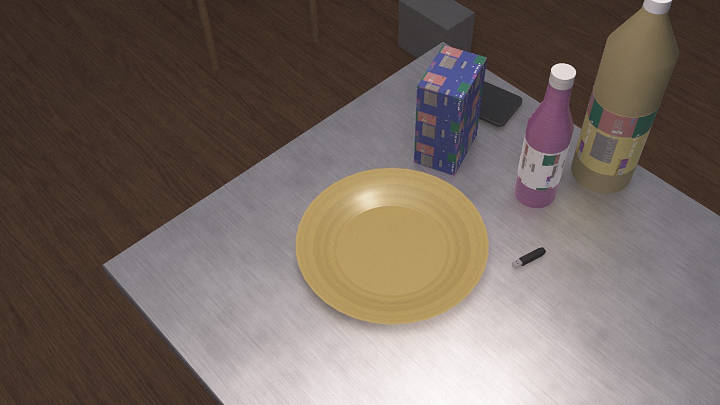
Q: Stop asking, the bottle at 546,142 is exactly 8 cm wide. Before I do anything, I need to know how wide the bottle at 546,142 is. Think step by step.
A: True size = 8.0 cm (from the question)
No estimate is needed, so the answer is 8.0 cm.
